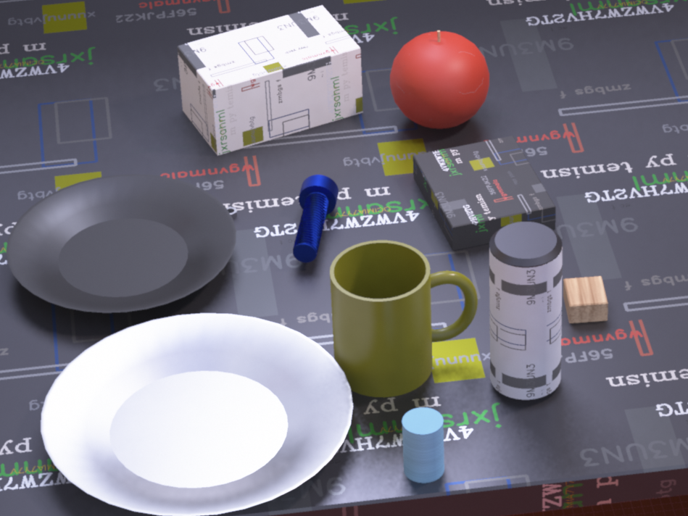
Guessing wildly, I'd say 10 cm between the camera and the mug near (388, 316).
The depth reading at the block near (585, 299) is 214 cm.
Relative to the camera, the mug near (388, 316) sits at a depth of 204 cm.
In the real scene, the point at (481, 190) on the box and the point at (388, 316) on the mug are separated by 24 cm, point to point.
